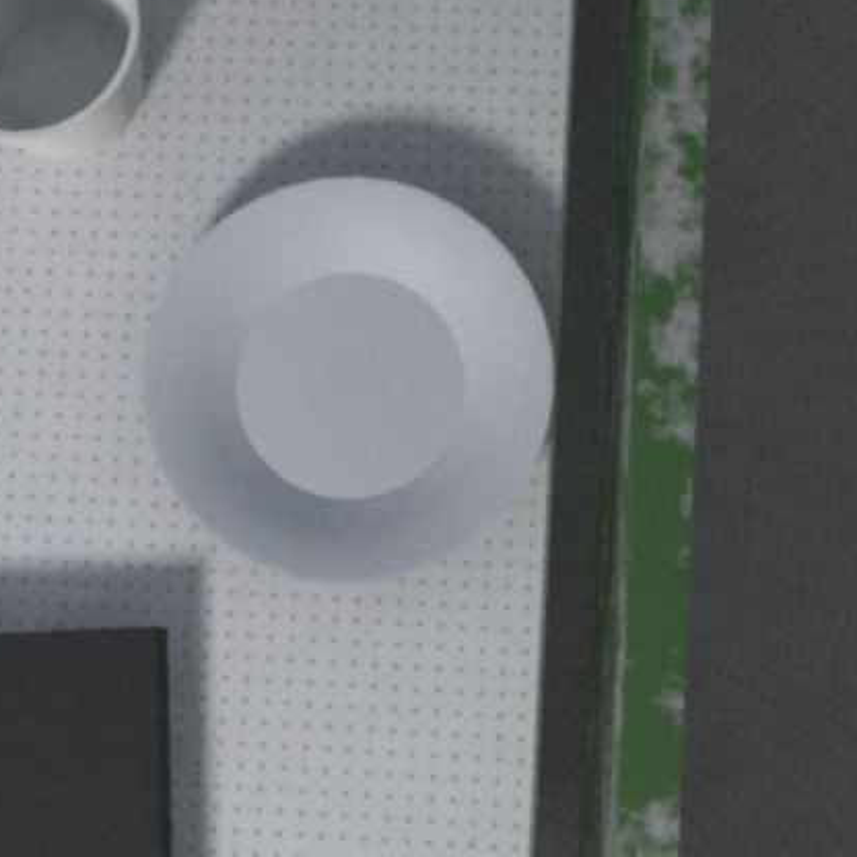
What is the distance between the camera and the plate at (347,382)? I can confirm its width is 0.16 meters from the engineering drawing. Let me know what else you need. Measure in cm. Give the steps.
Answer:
True size ≈ 16.0 cm (given)
Endpoints: (143, 381), (553, 381)
Size in pixels = 553 - 143 = 410 px
Focal length ≈ 2220 px
Depth = focal length * true size / size in pixels = 2220 * 16.0 / 410 = 86.6 cm
